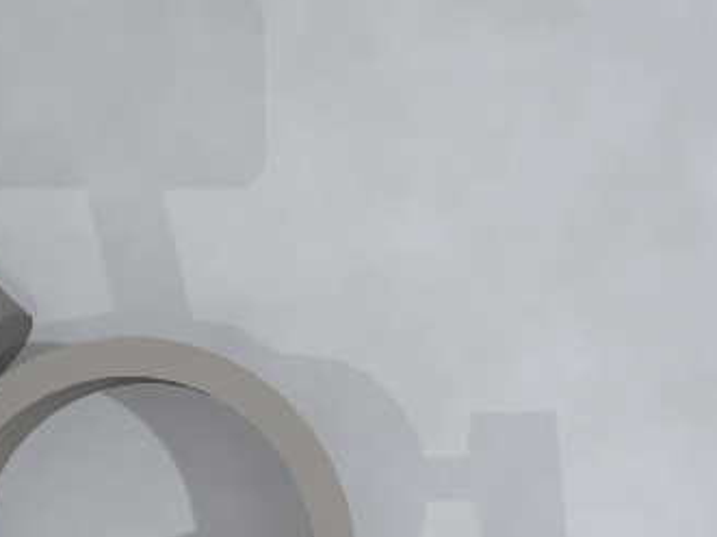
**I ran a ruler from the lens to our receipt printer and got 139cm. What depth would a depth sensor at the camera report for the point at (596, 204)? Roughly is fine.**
Approx. 21cm

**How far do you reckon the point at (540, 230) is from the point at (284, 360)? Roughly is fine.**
Approx. 7cm

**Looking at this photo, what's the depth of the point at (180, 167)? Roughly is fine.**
Approx. 20cm

